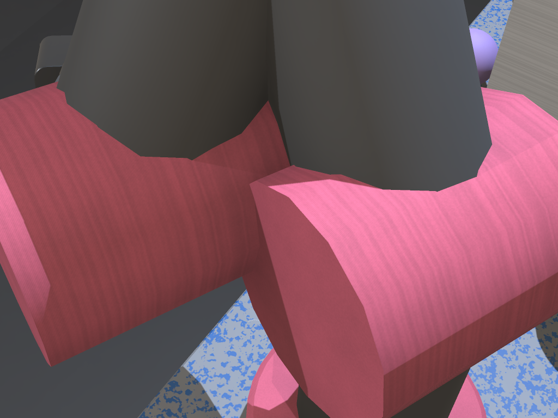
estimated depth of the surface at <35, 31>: 78.8 inches
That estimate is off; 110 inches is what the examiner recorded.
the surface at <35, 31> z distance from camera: 110 inches
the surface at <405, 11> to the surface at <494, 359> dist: 16.8 inches
